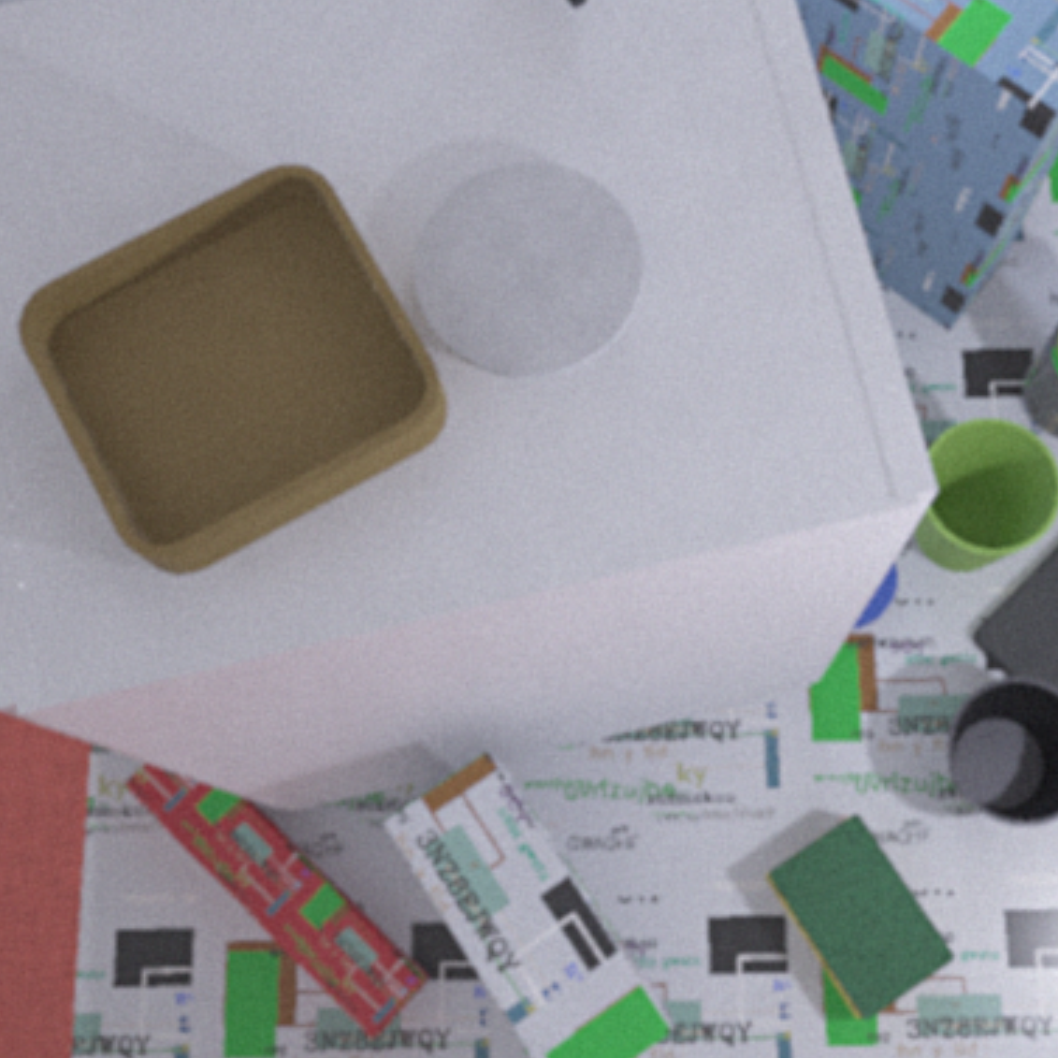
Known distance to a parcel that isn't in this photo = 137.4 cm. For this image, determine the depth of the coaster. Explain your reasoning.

True size ≈ 8.6 cm
Opposite edges: (416, 270), (641, 270)
Size in the image = 641 - 416 = 225 px
Focal length ≈ 1720 px
Depth = focal length * true size / size in the image = 1720 * 8.6 / 225 = 65.7 cm
